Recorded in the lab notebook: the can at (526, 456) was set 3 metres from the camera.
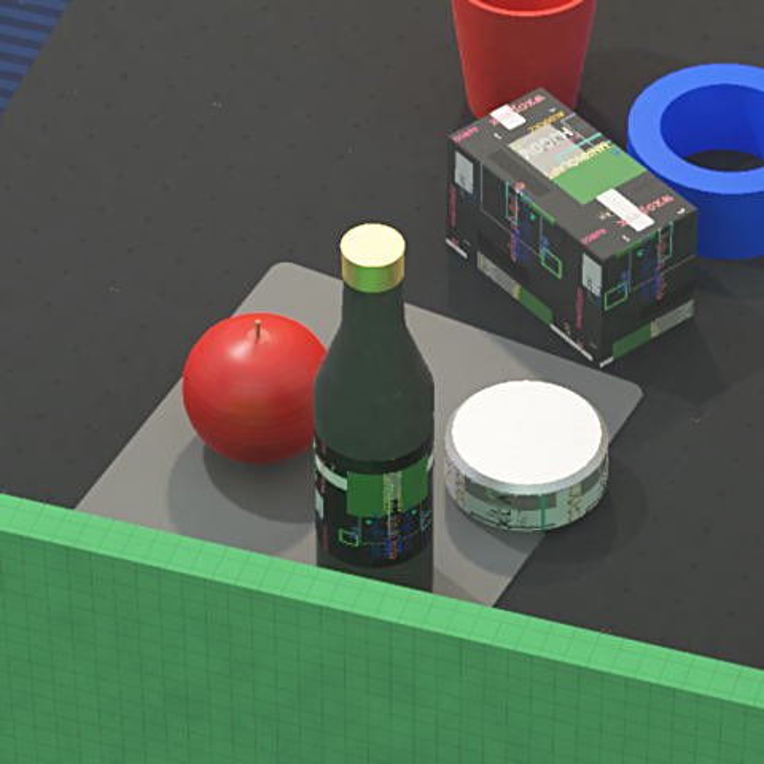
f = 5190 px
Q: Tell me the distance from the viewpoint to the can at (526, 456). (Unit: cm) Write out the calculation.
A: Distance from the camera = 300.0 cm (as stated)
So the depth is 300.0 cm.
